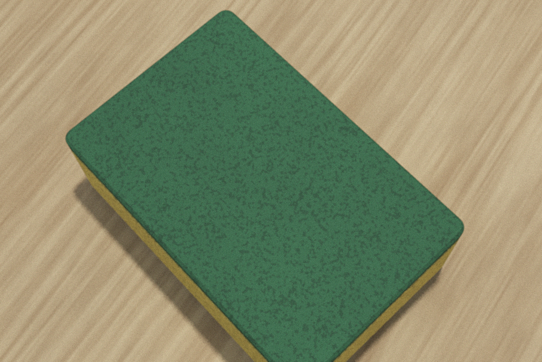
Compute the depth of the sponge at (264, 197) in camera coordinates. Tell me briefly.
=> Roughly 253 millimetres.
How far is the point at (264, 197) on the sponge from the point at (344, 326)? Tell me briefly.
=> Approximately 47 millimetres.
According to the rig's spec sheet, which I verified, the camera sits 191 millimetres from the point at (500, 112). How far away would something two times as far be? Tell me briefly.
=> That comes to 382 millimetres.
